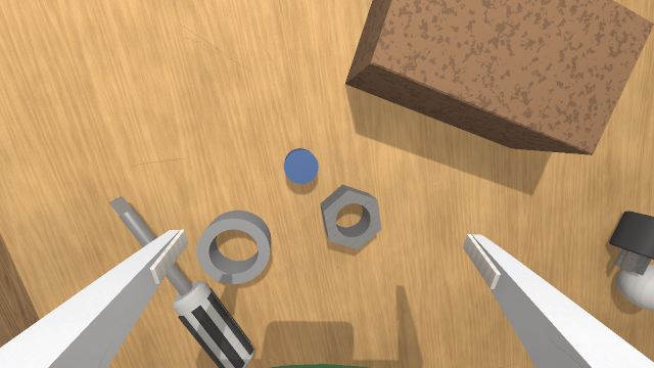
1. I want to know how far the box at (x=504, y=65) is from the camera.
141 millimetres
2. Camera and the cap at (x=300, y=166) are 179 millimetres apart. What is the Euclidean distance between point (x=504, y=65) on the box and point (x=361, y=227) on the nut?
130 millimetres
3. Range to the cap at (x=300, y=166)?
179 millimetres
